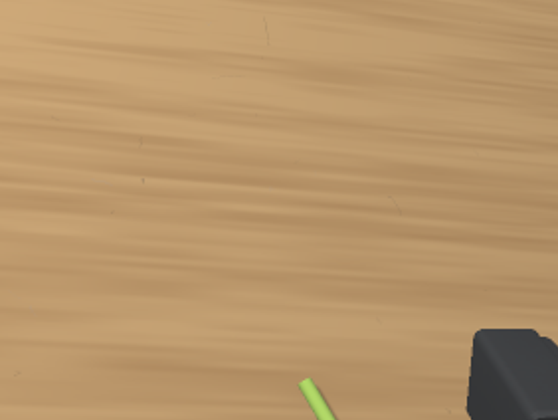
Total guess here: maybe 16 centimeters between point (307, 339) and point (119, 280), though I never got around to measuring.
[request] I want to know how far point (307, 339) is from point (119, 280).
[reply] Roughly 5.1 centimeters
